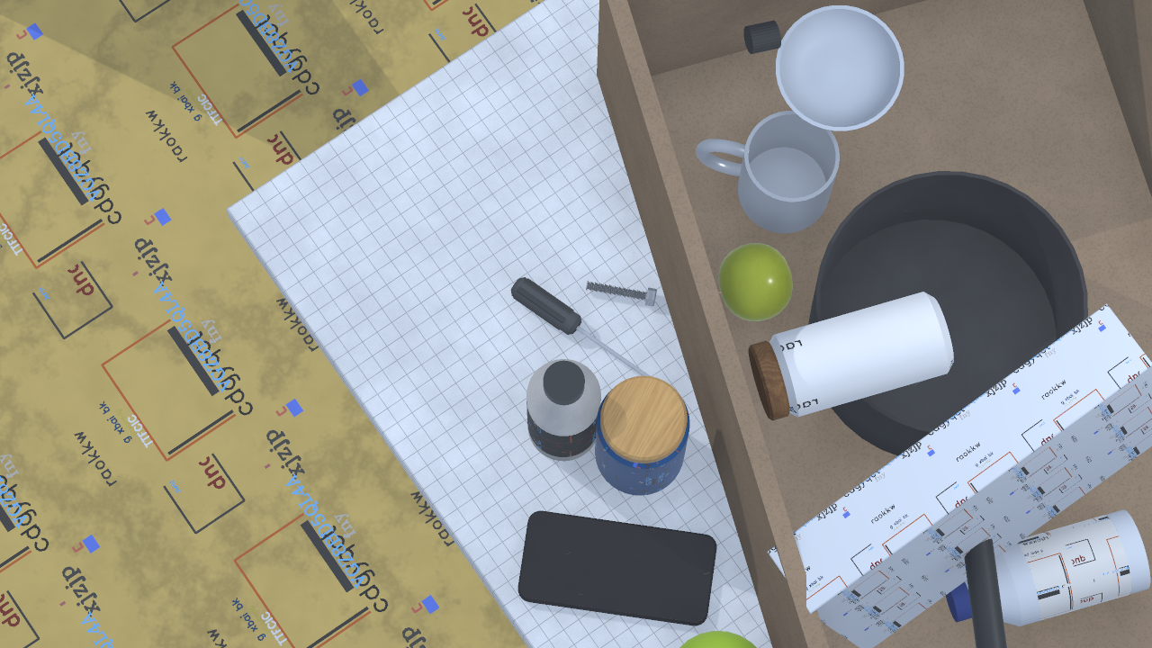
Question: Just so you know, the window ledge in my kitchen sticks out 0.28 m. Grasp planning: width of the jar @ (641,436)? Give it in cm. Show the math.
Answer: Depth ≈ 227.0 cm
Edges: (595, 432), (687, 439)
Apparent size = √((687 − 595)² + (439 − 432)²) = 92 px
Focal length ≈ 3140 px
Actual size = depth × apparent size ÷ focal length = 227.0 × 92 ÷ 3140 = 6.7 cm
